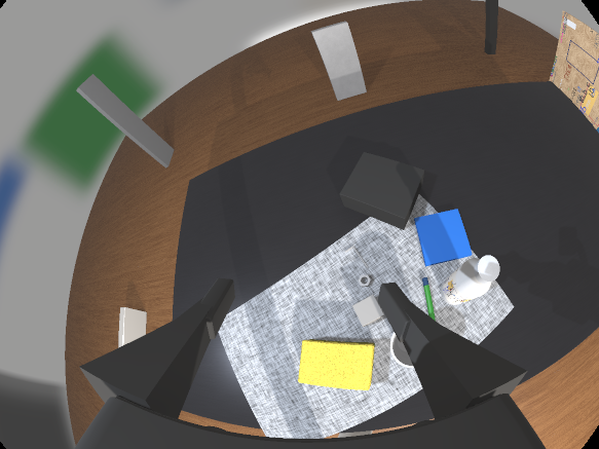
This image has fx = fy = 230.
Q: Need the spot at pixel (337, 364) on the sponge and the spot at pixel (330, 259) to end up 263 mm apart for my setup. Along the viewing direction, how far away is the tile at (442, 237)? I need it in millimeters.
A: about 346 mm
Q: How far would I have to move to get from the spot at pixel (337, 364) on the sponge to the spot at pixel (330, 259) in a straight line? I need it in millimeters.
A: about 191 mm
